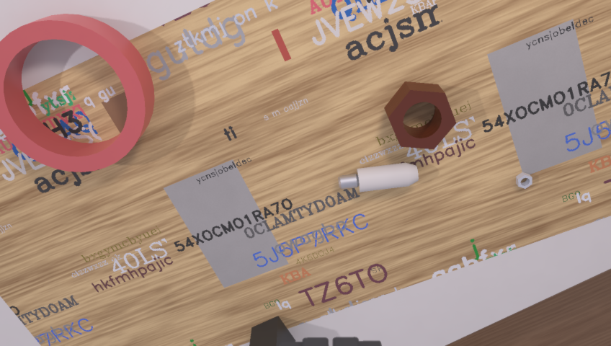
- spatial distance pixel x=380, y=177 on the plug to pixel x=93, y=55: 20.6 centimetres
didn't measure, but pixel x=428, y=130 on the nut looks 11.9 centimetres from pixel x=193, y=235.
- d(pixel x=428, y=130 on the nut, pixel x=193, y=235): 18.8 centimetres
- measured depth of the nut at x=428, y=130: 36.7 centimetres
